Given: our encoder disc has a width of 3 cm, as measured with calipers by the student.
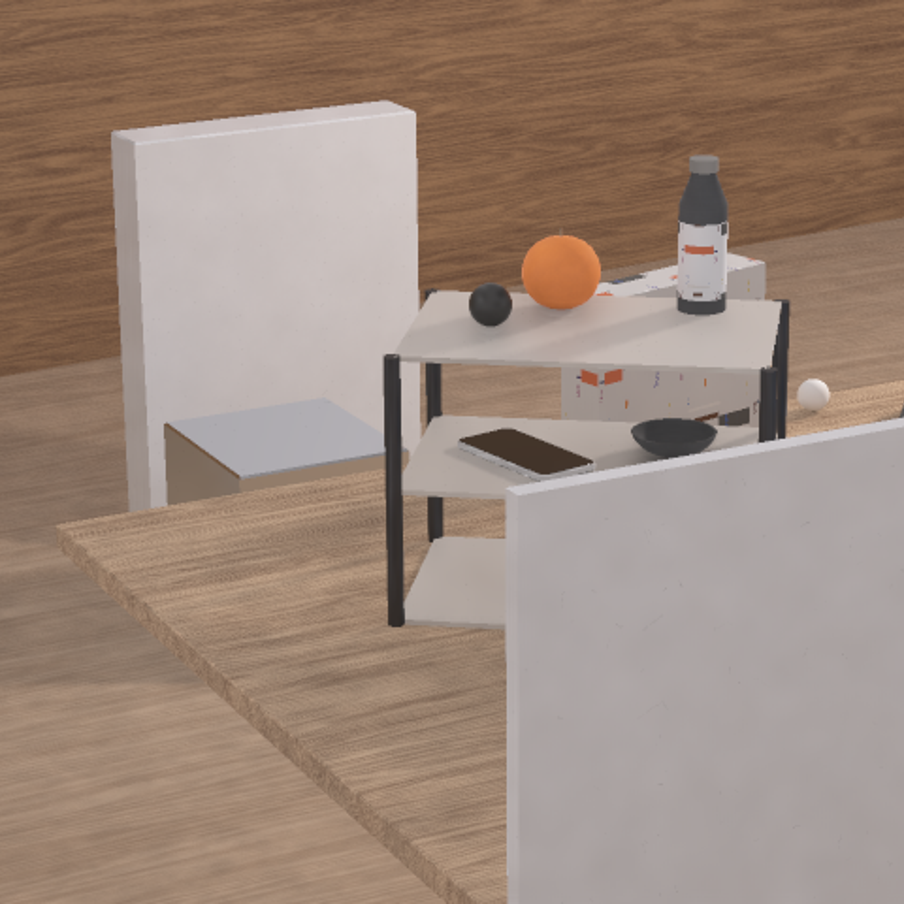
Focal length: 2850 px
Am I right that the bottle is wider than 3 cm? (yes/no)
Yes.

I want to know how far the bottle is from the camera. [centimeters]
Around 292 cm.

